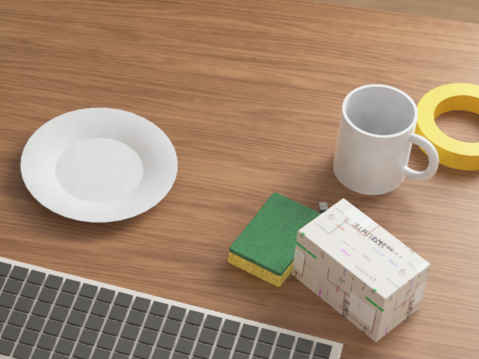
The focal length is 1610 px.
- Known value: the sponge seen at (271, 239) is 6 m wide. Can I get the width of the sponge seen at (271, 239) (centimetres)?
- About 6 cm, going by the photo. Is 6 m a typo?
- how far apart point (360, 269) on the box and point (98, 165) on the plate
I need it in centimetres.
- Straight line: 34 cm.
